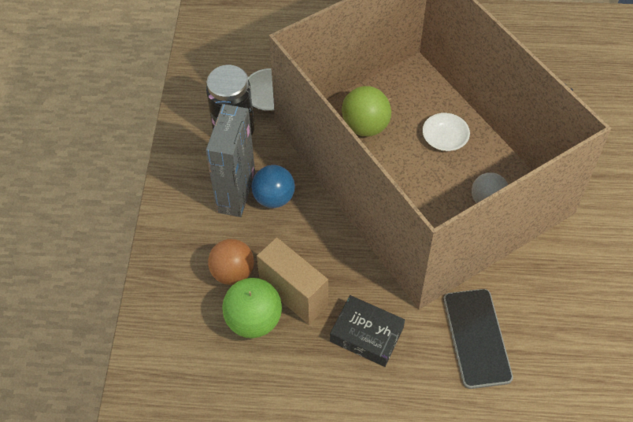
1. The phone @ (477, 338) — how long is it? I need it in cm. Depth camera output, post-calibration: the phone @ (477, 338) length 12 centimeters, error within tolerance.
12 centimeters
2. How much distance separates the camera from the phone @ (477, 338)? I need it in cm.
110 centimeters
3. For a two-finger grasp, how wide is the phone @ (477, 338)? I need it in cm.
6 centimeters
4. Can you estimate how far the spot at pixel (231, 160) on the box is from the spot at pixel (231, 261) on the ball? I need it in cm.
12 centimeters
